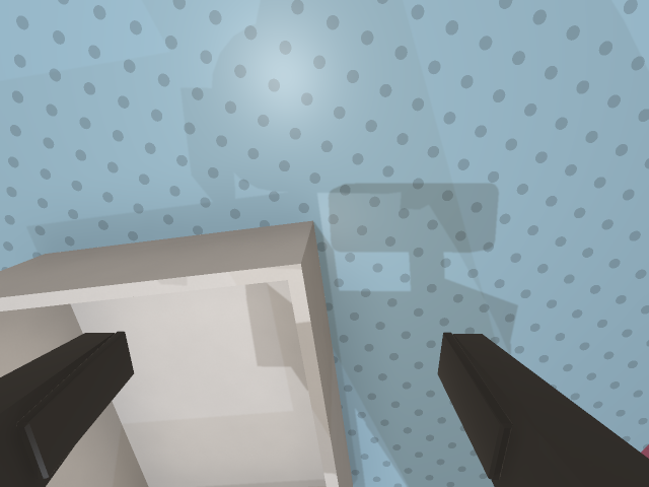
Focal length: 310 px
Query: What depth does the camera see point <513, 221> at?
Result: About 16.3 centimeters
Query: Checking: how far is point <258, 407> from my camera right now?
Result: About 20.4 centimeters
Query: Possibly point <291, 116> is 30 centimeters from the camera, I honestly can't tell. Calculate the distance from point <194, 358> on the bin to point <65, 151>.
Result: About 13.3 centimeters
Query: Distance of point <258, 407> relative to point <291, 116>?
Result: About 17.7 centimeters
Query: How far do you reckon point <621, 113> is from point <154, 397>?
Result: About 30.1 centimeters
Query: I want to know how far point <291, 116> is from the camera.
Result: About 15.1 centimeters
